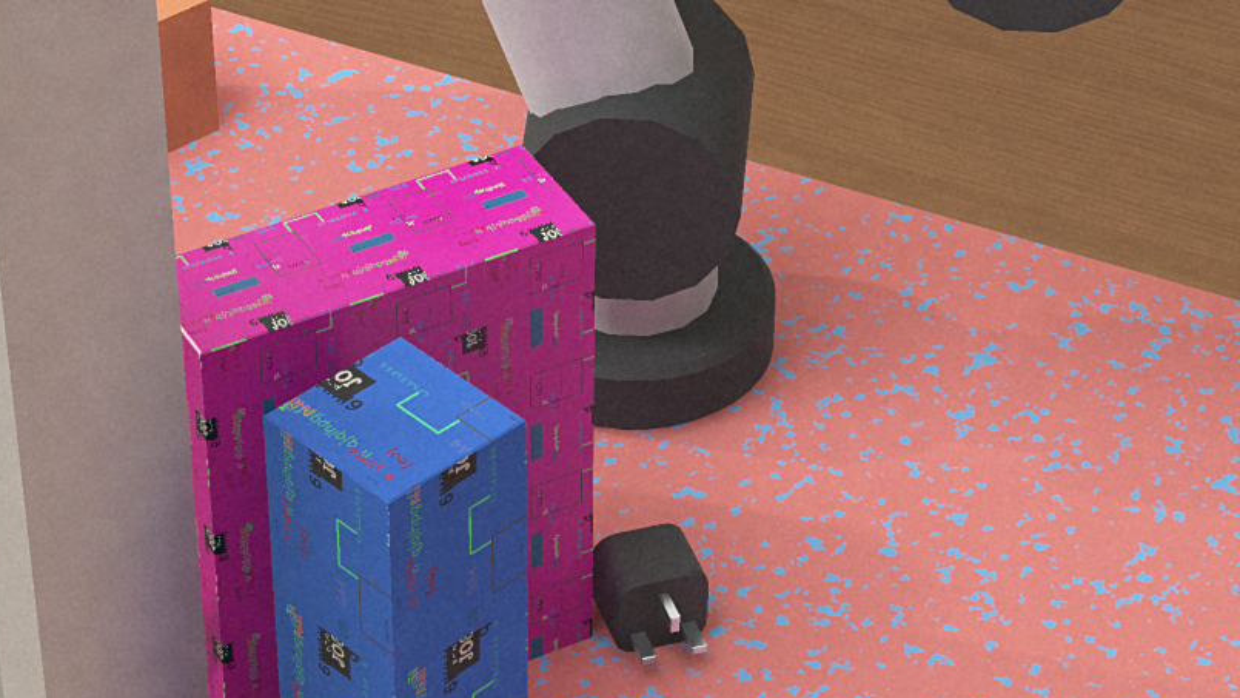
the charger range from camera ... 173 centimetres
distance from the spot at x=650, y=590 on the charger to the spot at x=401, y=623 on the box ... 22 centimetres
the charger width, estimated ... 5 centimetres
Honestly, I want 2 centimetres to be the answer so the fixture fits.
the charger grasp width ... 5 centimetres
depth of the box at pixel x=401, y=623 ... 154 centimetres
